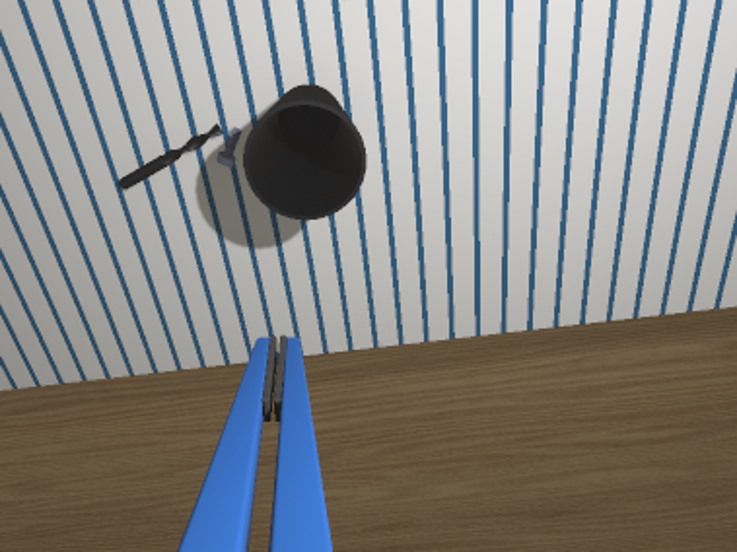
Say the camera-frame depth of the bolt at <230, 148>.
46.8 cm.
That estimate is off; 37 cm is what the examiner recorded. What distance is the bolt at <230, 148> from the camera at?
37 cm.
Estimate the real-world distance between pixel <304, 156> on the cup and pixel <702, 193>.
27.9 cm.
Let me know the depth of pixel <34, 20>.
33.1 cm.
